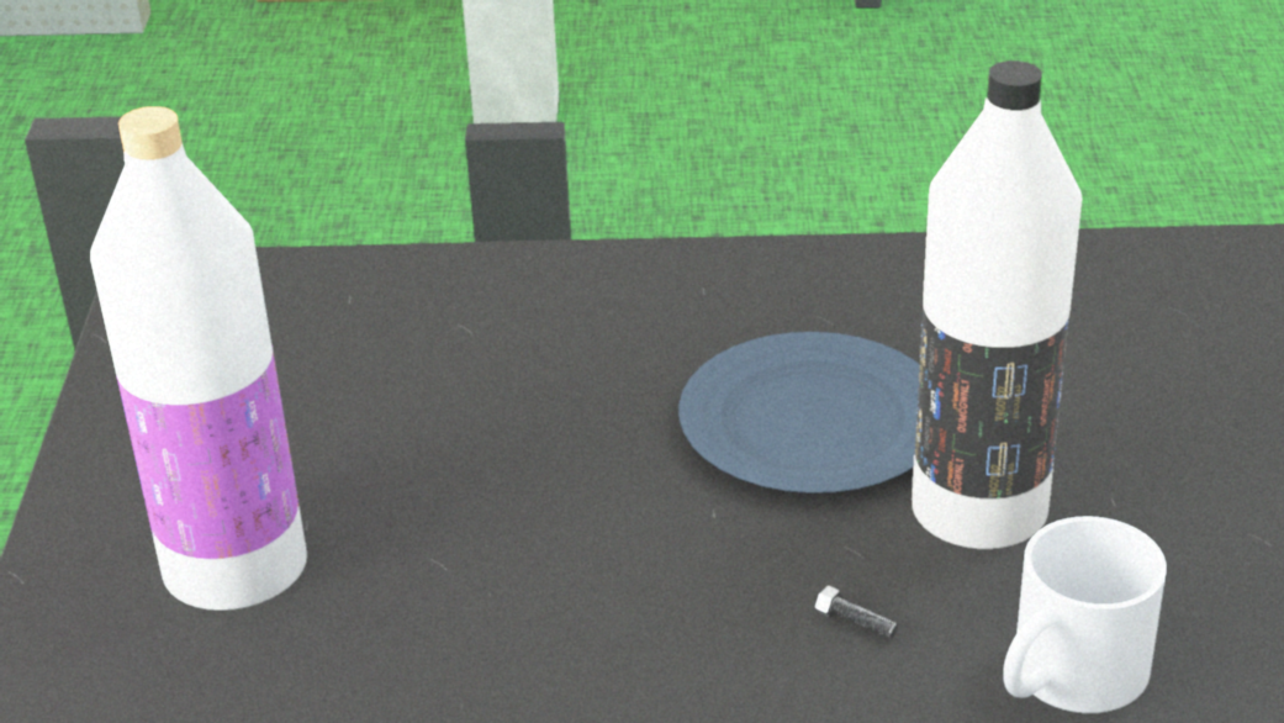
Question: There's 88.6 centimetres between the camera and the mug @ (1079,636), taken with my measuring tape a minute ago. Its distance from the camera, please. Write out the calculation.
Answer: Distance from the camera ≈ 88.6 cm, as given
So the depth is 88.6 cm.
